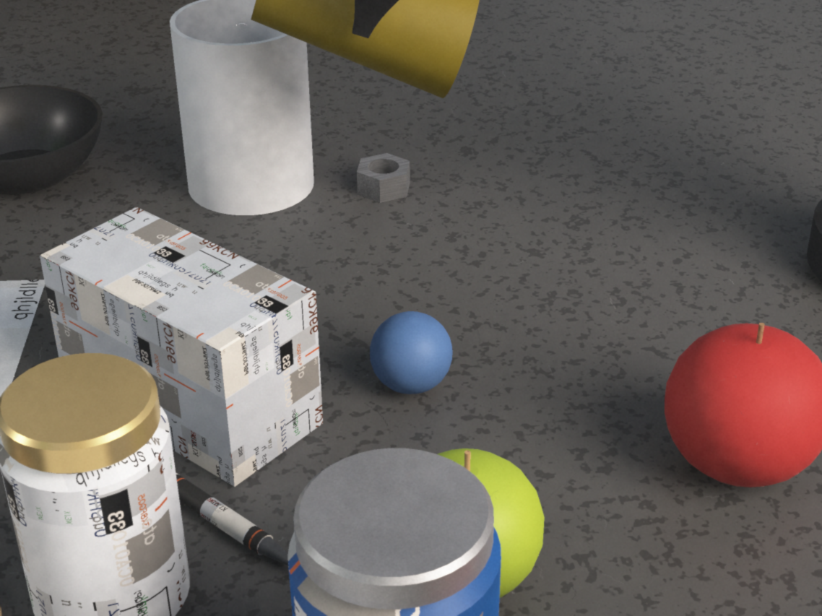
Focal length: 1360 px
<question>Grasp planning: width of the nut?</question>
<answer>3.3 cm</answer>
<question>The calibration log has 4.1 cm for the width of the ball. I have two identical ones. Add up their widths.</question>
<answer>8.2 cm</answer>
